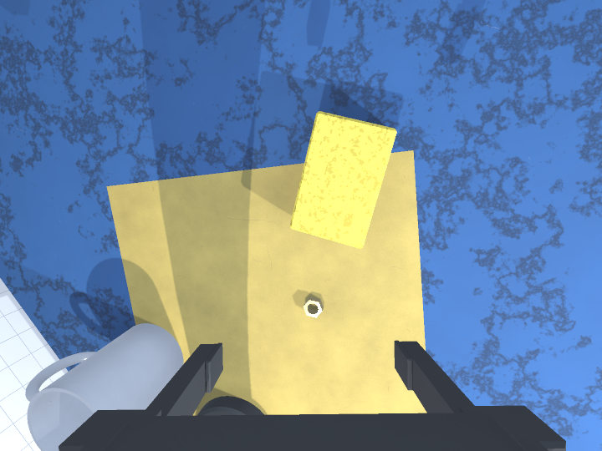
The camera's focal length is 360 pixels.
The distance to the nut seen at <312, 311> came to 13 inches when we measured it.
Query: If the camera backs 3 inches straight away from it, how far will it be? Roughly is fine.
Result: That would be 16 inches.
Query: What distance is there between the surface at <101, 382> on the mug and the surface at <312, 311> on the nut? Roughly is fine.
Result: It comes to 7 inches.
